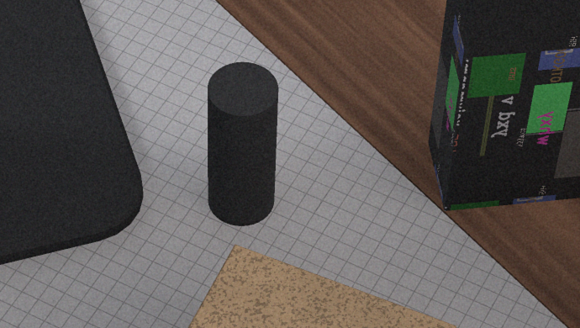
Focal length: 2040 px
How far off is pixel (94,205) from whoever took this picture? 878 mm
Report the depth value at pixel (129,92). 931 mm
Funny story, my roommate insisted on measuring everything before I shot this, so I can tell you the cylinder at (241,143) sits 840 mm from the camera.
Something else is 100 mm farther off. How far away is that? 940 mm
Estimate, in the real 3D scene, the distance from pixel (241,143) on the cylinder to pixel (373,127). 98 mm
